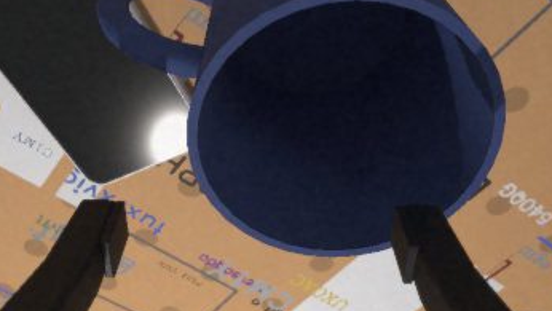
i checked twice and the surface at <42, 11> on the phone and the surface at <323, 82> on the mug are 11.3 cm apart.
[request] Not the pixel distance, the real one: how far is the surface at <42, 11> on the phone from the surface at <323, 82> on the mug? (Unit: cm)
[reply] 11.3
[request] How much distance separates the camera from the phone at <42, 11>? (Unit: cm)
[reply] 20.6
